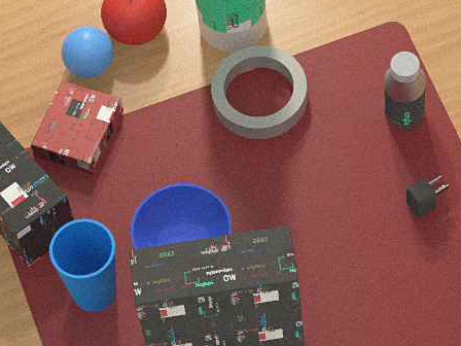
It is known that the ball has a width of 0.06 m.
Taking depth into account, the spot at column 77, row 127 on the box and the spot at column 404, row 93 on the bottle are 0.38 m apart.
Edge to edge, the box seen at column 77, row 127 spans 0.08 m.
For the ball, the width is 0.06 m.
